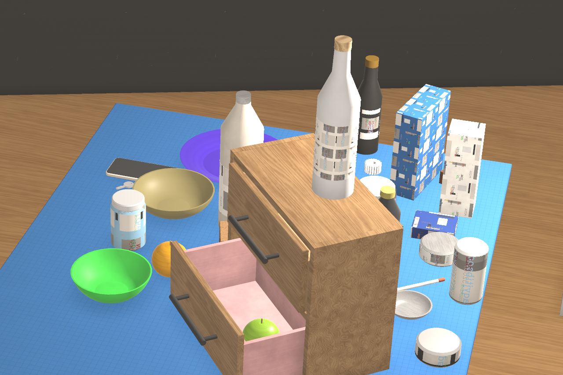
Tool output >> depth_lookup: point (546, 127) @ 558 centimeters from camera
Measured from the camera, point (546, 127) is 558 centimeters away.
